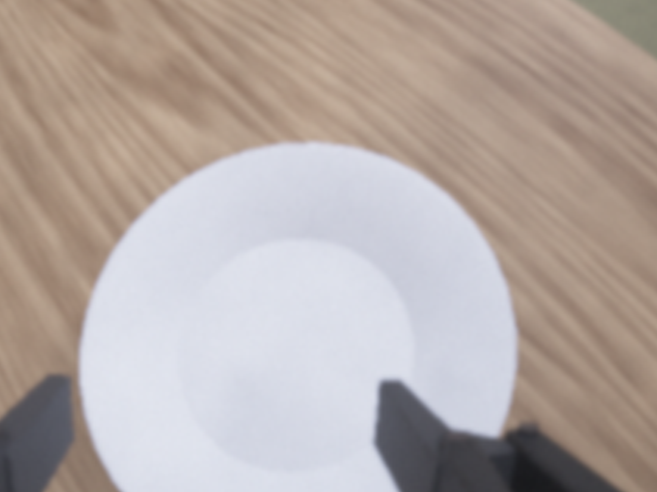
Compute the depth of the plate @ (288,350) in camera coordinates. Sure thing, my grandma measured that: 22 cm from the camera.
According to the information above, 22 cm.
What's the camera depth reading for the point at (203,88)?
That's 27 cm.
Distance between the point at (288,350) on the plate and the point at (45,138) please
It comes to 17.1 cm.
